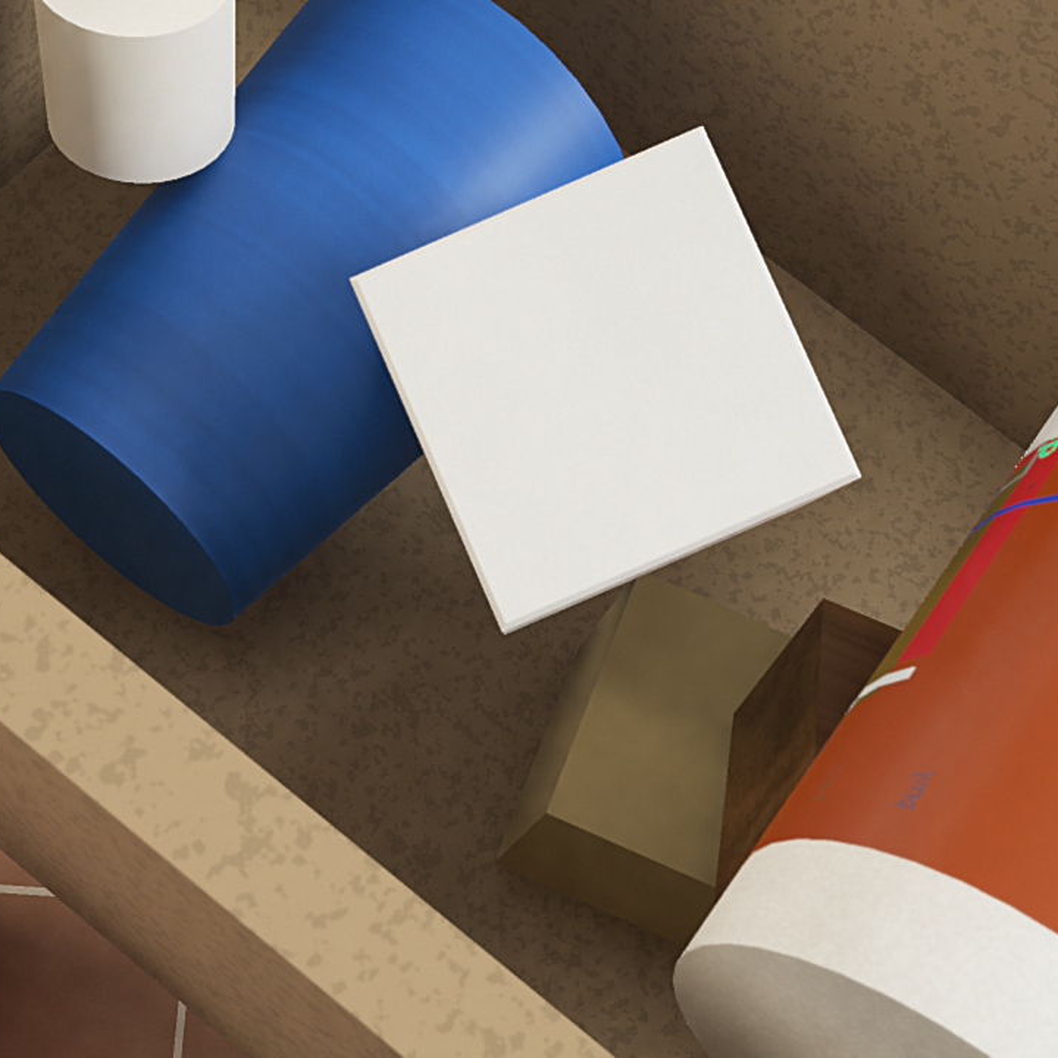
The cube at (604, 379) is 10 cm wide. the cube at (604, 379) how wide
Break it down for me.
Real size = 10.0 cm (as stated)
So the width is 10.0 cm.
